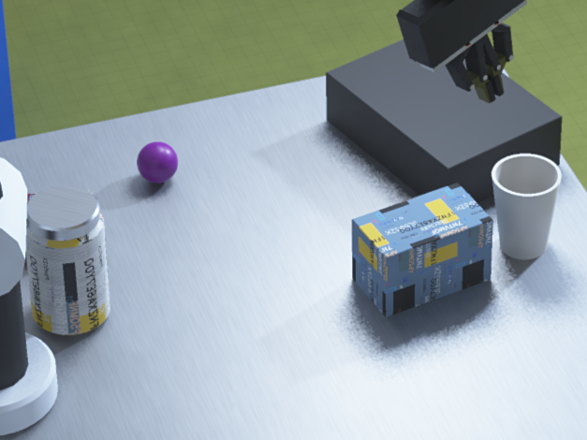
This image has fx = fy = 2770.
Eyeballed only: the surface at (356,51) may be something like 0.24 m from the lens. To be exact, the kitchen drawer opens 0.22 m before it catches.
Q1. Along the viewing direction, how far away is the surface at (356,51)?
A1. 4.45 m.

